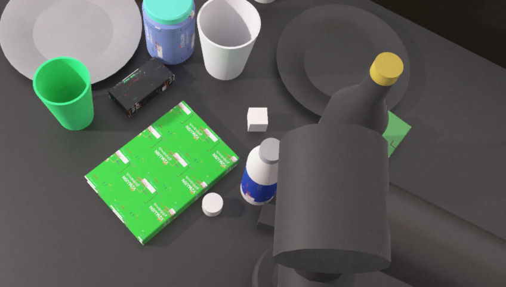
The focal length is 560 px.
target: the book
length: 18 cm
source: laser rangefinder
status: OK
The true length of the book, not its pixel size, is 18 cm.
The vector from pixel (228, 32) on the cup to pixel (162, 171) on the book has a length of 24.6 cm.
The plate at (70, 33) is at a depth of 88.4 cm.
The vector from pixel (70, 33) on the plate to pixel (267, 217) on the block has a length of 42.7 cm.
